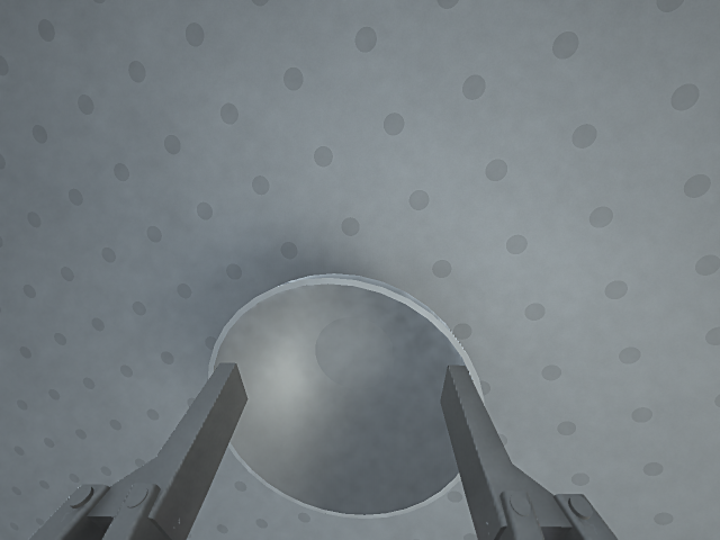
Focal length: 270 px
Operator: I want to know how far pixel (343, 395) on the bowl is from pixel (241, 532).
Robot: 21.2 cm
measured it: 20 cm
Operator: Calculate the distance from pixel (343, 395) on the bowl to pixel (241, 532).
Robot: 20 cm
